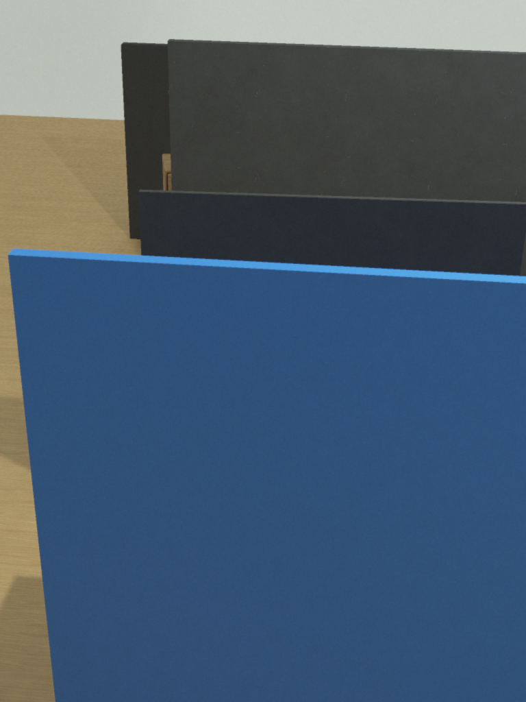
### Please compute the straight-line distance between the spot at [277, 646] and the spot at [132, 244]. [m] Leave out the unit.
3.3

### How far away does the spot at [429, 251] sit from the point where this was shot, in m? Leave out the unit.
1.63

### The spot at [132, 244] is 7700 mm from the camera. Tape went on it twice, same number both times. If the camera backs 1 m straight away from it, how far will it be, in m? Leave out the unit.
8.7

